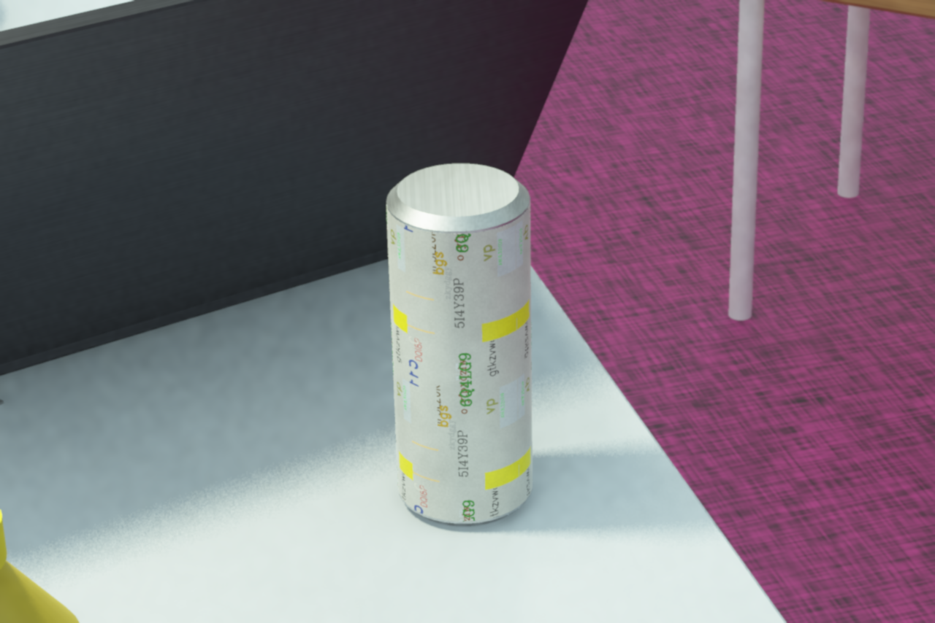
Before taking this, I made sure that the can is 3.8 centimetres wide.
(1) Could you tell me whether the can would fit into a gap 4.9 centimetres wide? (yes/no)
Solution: Yes
